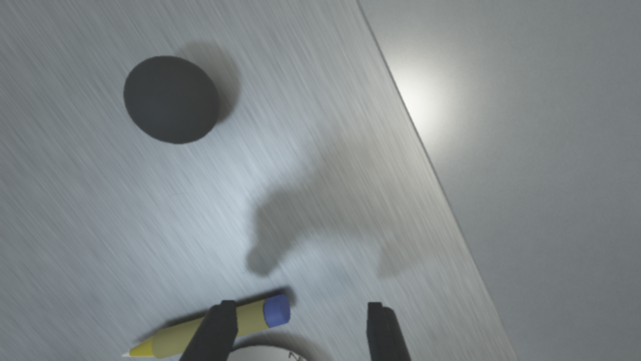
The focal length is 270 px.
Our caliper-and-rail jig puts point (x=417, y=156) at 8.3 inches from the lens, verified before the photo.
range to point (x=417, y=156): 8.3 inches.
